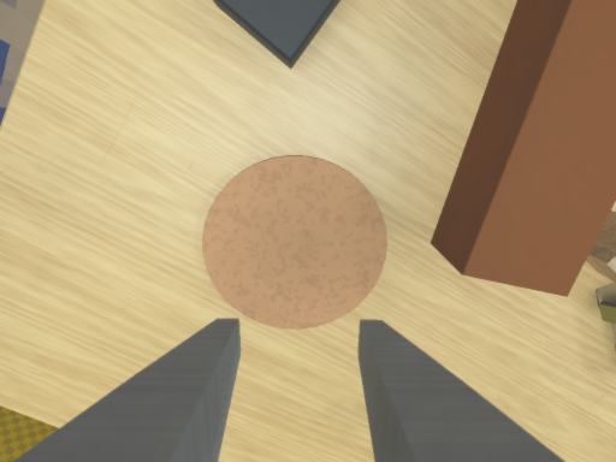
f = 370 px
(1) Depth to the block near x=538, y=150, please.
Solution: ~152 mm
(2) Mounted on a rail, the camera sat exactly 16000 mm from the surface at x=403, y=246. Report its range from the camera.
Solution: About 210 mm, going by the photo. Is 16000 mm a typo?
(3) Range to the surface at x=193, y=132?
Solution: ~186 mm
